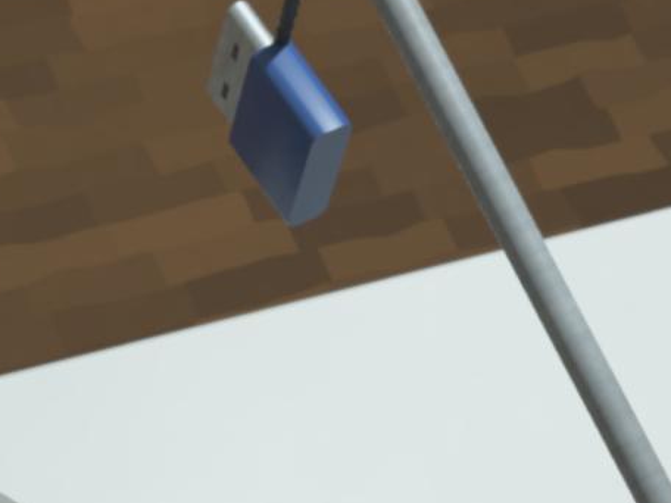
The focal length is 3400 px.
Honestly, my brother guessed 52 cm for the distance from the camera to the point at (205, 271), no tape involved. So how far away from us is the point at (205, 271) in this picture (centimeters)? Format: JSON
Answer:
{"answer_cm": 191.1}
